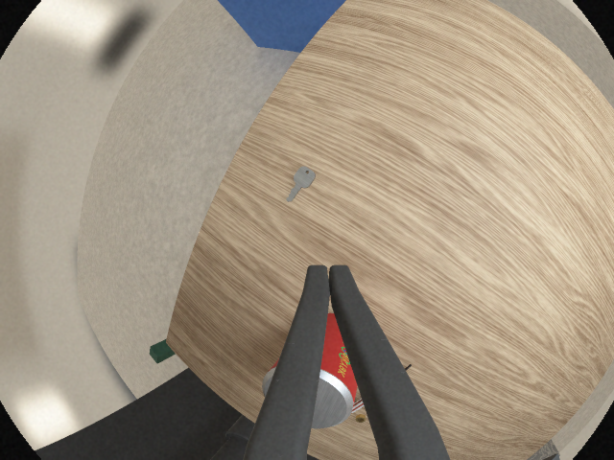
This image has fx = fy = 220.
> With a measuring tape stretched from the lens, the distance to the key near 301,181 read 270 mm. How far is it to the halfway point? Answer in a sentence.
That comes to 135 mm.
